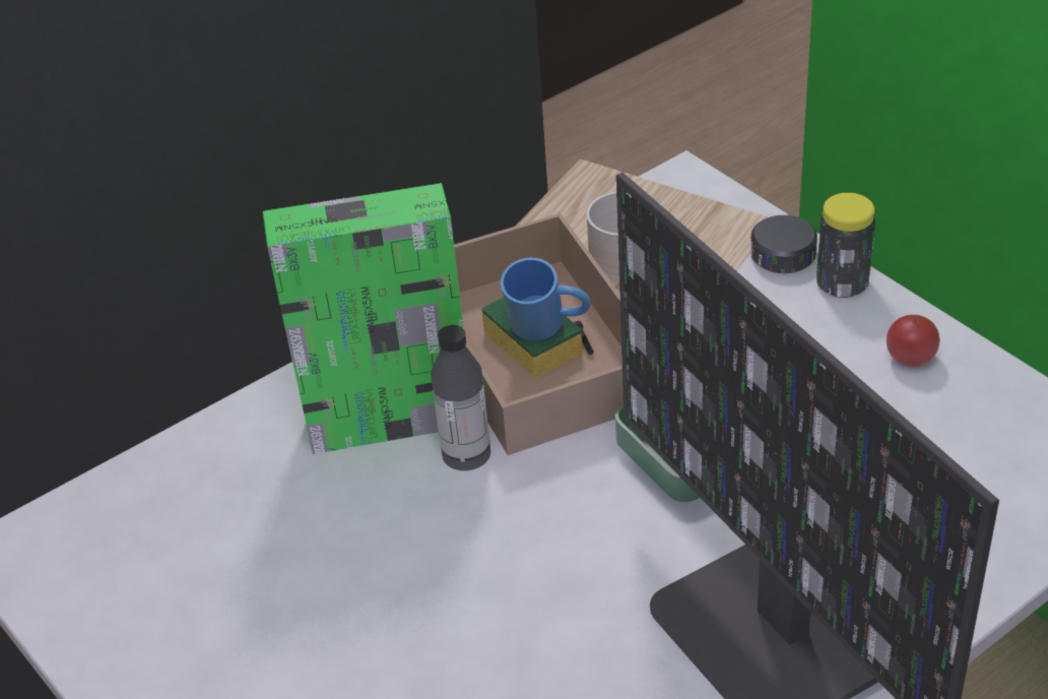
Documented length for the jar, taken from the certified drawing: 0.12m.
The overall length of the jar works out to 0.12m.
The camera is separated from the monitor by 1.43m.
